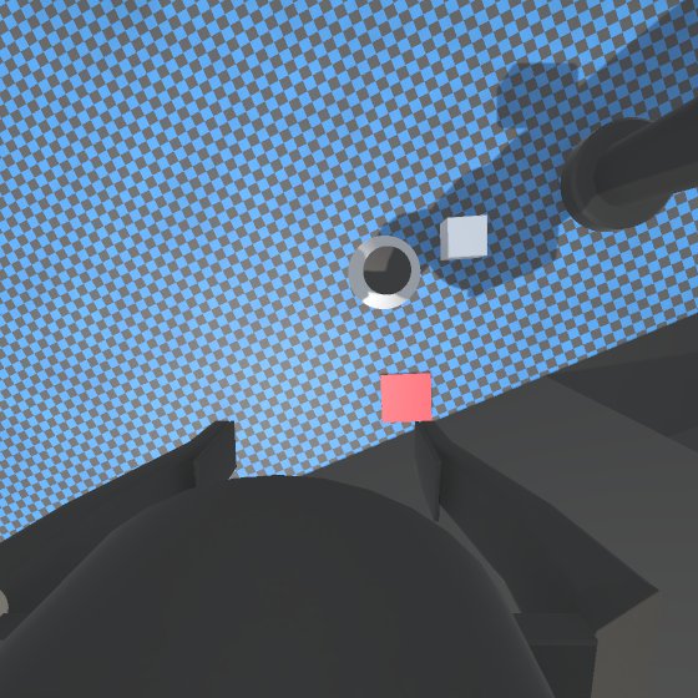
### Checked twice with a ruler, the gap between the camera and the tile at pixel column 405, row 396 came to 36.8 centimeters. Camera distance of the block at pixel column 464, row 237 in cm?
~31.1 centimeters.

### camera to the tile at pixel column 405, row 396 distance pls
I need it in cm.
36.8 centimeters.

